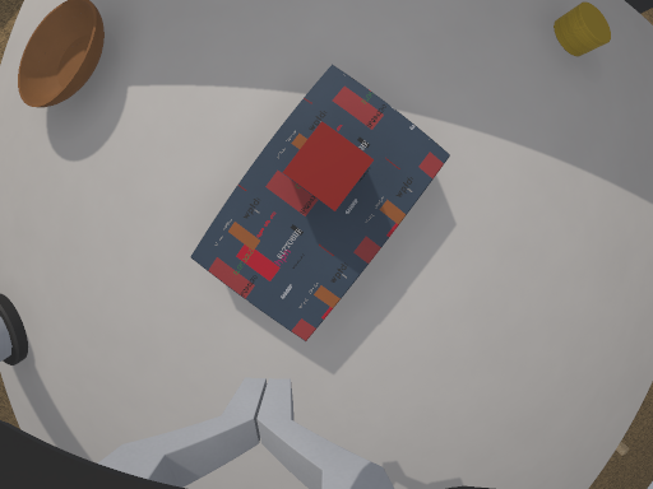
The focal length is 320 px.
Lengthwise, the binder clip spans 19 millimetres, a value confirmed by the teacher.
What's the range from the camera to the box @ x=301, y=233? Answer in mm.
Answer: Looks like 187 millimetres.
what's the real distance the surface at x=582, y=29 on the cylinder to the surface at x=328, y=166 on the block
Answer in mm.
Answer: They're about 269 millimetres apart.
